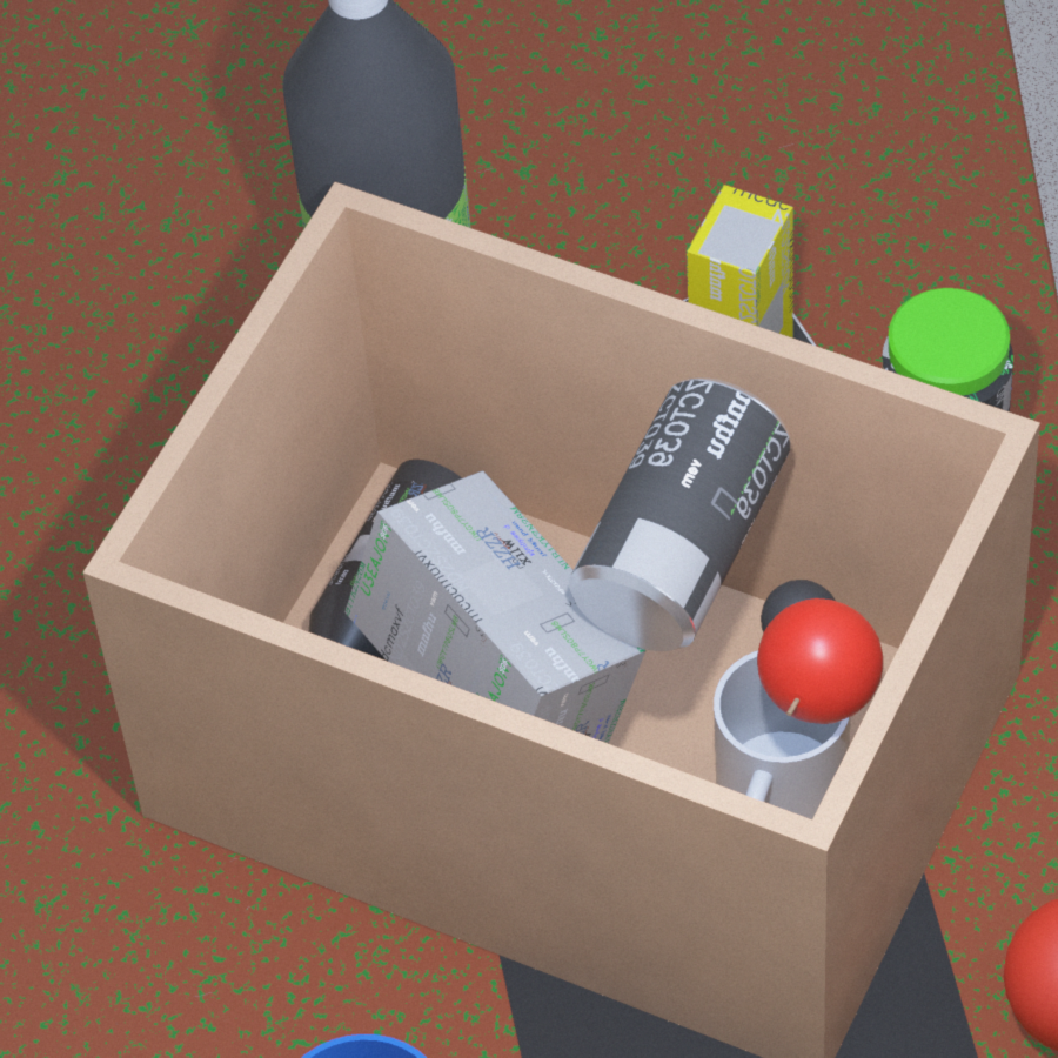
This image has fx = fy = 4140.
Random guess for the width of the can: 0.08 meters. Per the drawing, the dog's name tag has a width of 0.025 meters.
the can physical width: 0.07 meters
